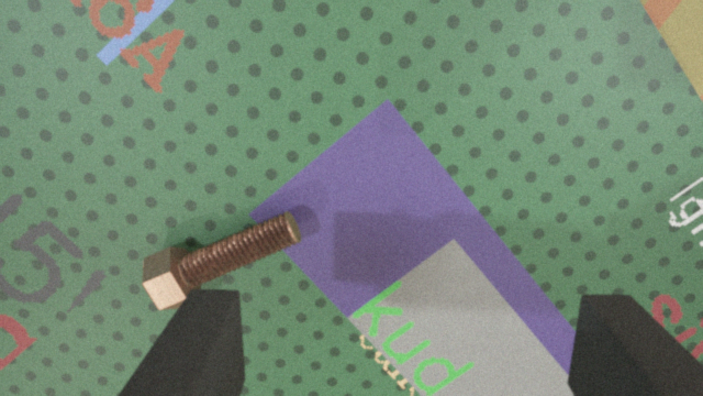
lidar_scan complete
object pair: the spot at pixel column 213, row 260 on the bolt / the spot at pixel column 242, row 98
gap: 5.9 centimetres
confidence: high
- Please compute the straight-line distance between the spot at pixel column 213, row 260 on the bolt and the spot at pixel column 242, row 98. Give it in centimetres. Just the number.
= 5.9
